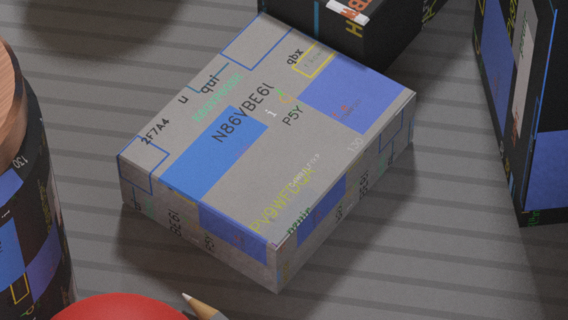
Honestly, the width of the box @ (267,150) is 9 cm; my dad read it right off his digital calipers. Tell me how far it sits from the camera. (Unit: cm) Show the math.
True size = 9.0 cm, as given
Endpoints: (184, 238), (344, 55)
Apparent size = √((344 − 184)² + (238 − 55)²) = 243 px
Focal length ≈ 1650 px
Distance from the camera = focal length × true size ÷ apparent size = 1650 × 9.0 ÷ 243 = 61.1 cm
